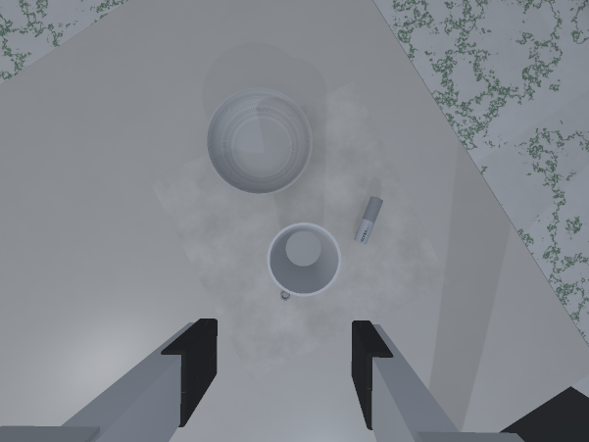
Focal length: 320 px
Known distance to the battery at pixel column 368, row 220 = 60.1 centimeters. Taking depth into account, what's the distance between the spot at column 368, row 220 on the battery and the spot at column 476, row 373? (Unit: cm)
38.5

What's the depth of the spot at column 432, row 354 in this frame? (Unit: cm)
62.9

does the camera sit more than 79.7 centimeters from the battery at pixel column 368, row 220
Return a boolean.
false

